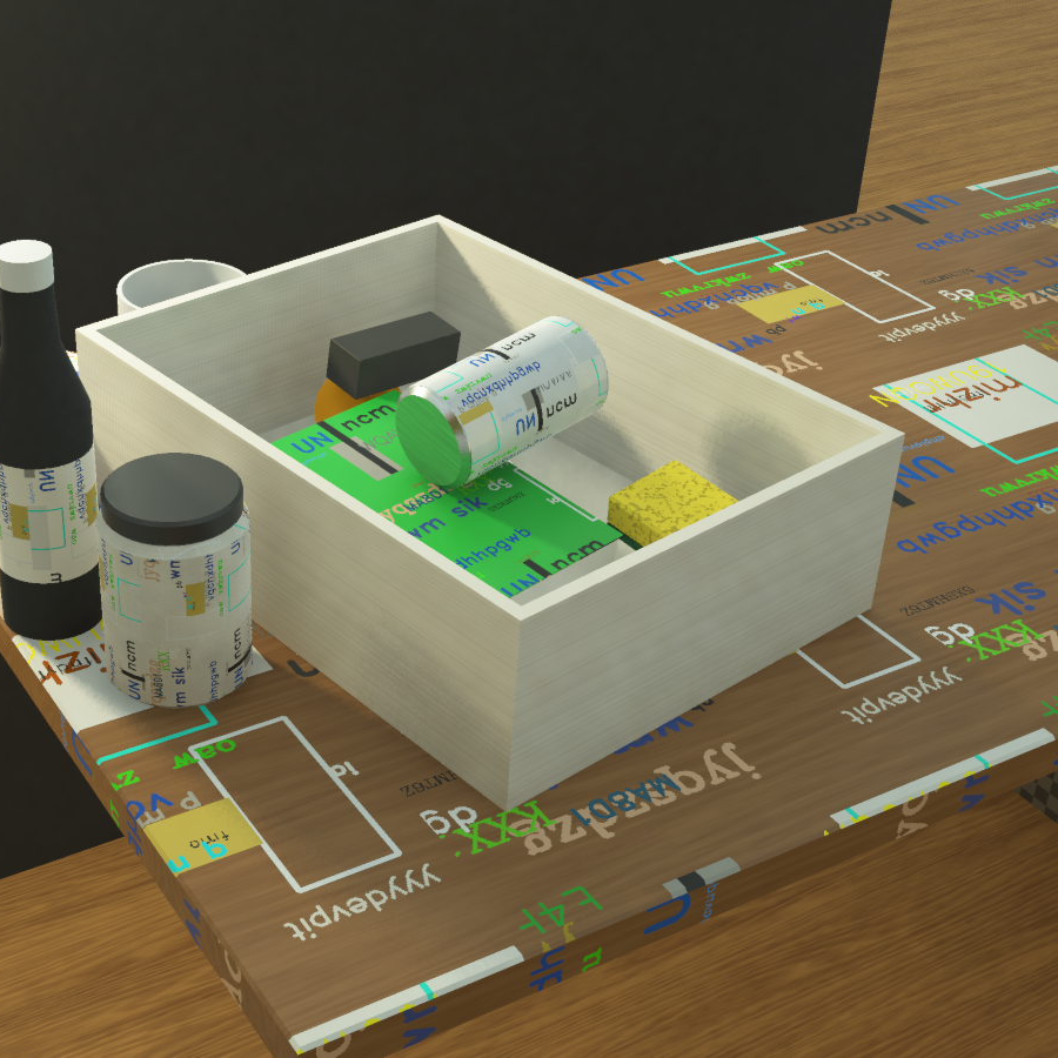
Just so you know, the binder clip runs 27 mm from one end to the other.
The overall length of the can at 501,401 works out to 133 mm.
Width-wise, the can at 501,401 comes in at 64 mm.
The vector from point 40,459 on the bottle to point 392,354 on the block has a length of 277 mm.
